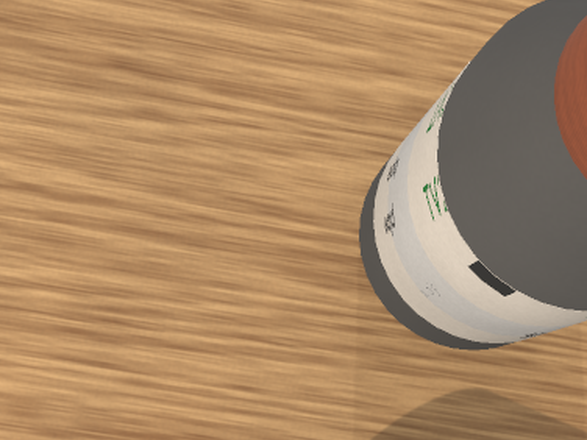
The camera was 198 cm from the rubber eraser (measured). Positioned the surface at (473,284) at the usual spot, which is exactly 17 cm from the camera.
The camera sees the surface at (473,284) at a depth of 17 cm.
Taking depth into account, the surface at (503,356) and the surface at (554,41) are 9 cm apart.
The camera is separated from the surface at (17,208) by 21 cm.
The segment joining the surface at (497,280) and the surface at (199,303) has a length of 7 cm.
